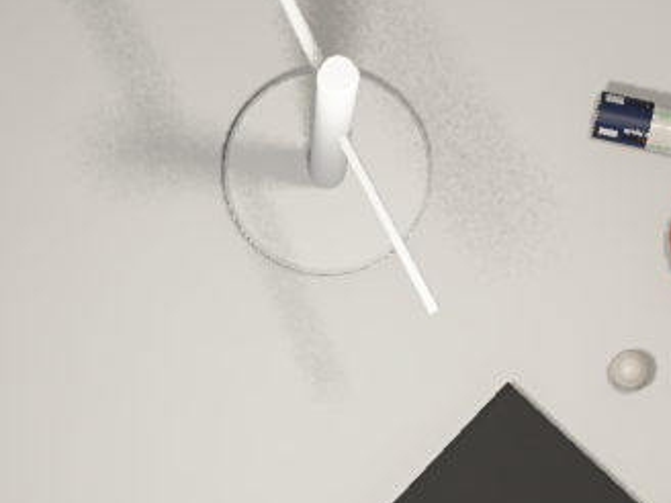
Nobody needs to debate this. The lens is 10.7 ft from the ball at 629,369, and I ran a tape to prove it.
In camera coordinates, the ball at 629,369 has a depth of 10.7 ft.
